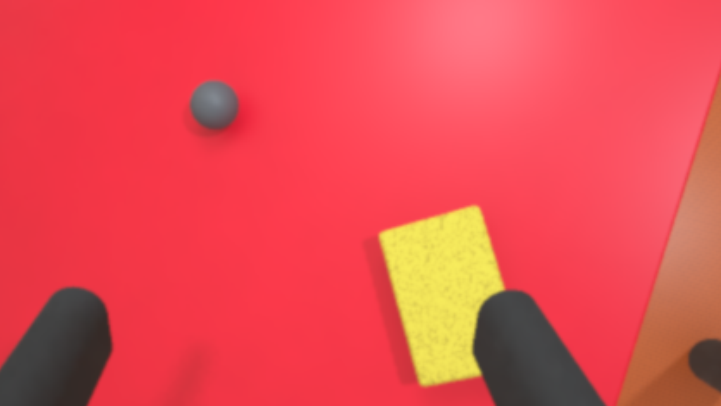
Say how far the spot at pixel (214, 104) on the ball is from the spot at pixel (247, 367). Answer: 209 millimeters.
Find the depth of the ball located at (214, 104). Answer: 443 millimeters.
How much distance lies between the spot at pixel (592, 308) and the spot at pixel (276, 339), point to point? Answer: 227 millimeters.
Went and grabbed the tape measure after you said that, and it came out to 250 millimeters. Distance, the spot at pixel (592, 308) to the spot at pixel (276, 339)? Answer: 250 millimeters.
